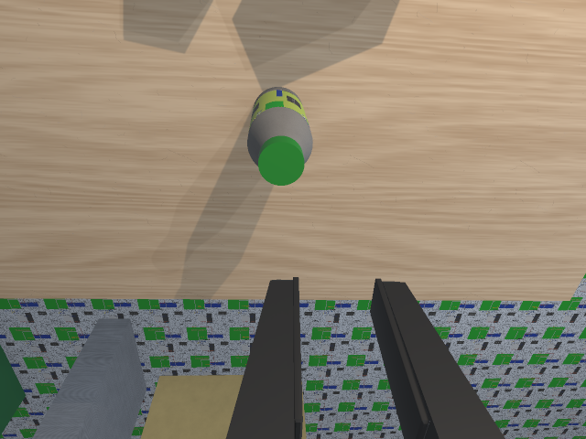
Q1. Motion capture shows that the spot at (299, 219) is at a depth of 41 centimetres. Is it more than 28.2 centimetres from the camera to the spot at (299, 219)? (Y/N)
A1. Y

